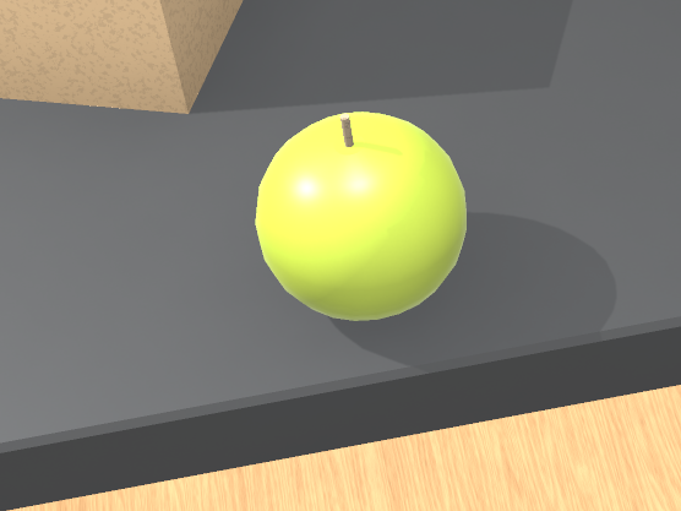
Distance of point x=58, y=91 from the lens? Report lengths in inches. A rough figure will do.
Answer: 23
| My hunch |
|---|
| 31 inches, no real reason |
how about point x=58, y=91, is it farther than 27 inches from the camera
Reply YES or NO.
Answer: NO
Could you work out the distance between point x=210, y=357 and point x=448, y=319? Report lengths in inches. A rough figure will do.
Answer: 3
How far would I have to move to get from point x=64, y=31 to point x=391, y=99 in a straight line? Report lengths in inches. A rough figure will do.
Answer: 4
